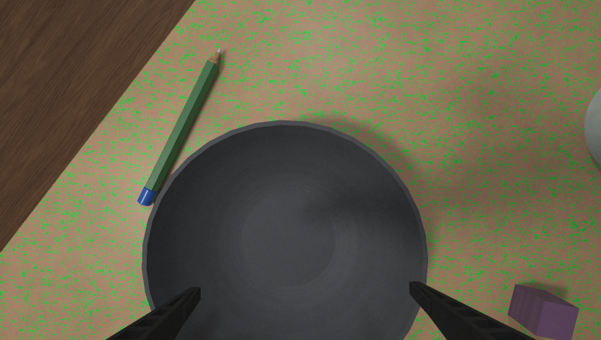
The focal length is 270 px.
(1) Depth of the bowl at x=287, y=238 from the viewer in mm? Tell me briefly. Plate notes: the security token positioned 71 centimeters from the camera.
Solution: The camera sees the bowl at x=287, y=238 at a depth of 220 millimeters.
